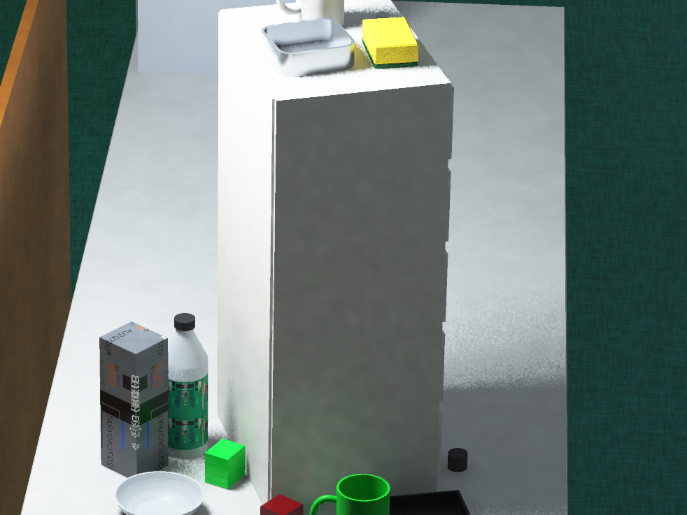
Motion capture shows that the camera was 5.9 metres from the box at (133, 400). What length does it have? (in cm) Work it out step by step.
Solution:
Depth ≈ 590.0 cm, as given
Opposite edges: (133, 322), (134, 474)
Size in the image = √((134 − 133)² + (474 − 322)²) = 152 px
Focal length ≈ 3780 px
Actual size = depth × size in the image ÷ focal length = 590.0 × 152 ÷ 3780 = 23.7 cm
